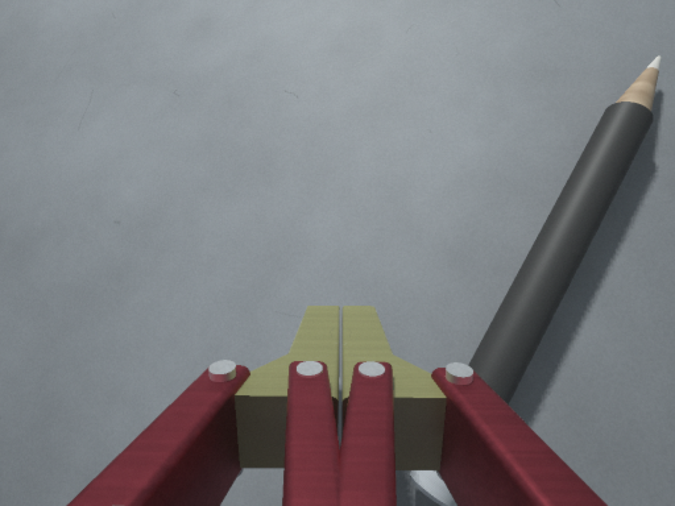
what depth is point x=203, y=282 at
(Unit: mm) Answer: 130 millimeters
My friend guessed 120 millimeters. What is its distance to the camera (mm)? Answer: 130 millimeters
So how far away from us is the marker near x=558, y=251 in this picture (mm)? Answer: 99 millimeters
